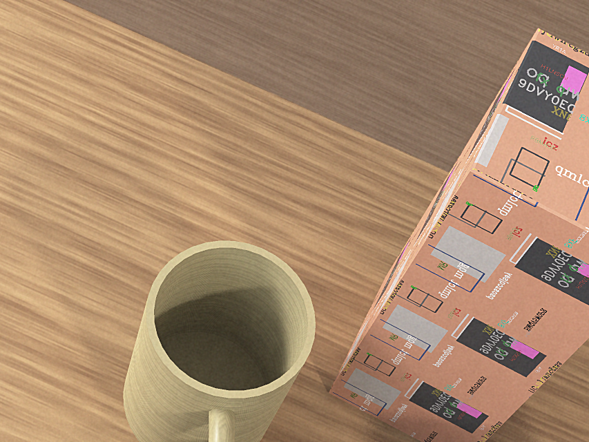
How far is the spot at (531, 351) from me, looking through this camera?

about 51.2cm

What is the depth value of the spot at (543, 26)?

about 166.6cm

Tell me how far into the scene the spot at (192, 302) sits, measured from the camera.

about 58cm

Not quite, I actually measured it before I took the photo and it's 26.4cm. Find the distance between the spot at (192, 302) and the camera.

26.4cm

